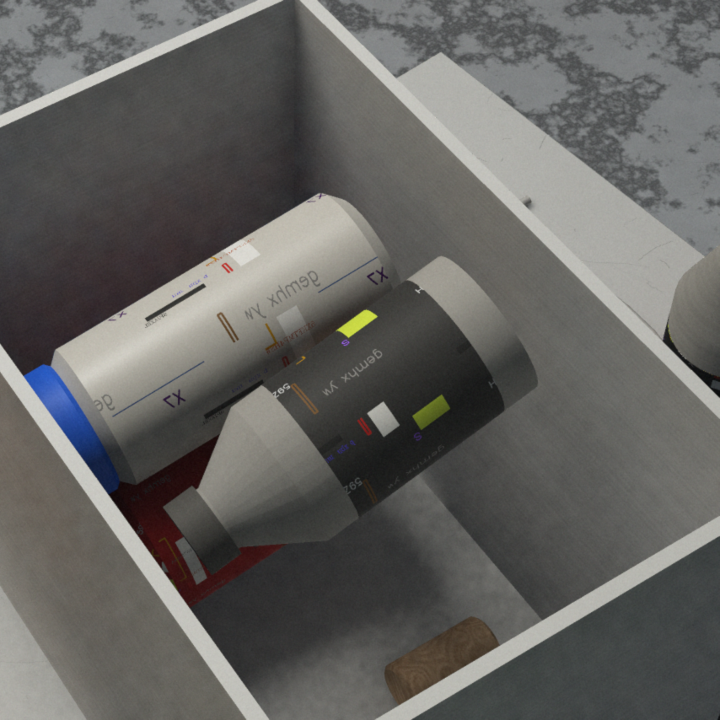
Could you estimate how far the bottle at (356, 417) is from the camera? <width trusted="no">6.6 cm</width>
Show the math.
True size ≈ 5.8 cm
Endpoints: (295, 360), (392, 493)
Apparent size = √((392 - 295)² + (493 - 360)²) = 165 px
Focal length ≈ 1890 px
Distance = focal length × true size / apparent size = 1890 × 5.8 / 165 = 66.4 cm
